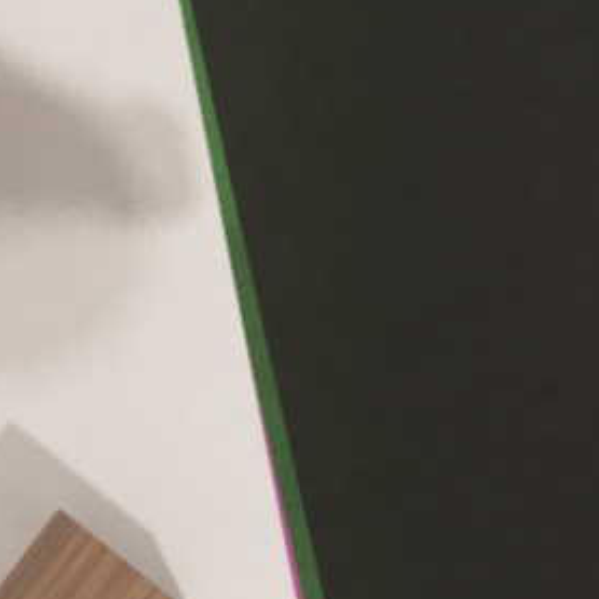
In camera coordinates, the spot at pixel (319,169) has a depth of 82 cm.
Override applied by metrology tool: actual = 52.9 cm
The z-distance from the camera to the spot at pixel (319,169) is 52.9 cm.
